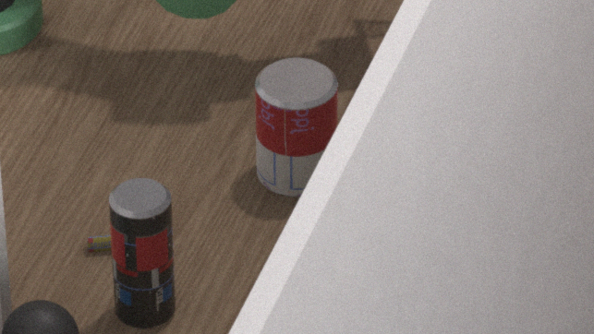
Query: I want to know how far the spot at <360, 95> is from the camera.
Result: I'd say 8.1 feet.
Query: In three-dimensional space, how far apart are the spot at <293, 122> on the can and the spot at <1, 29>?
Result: It comes to 1.2 feet.
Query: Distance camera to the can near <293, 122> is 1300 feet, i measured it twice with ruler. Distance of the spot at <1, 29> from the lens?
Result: The depth is 10.3 feet.
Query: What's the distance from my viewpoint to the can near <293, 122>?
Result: It looks closer to 9.7 feet, so I'd double-check that 1300 feet.
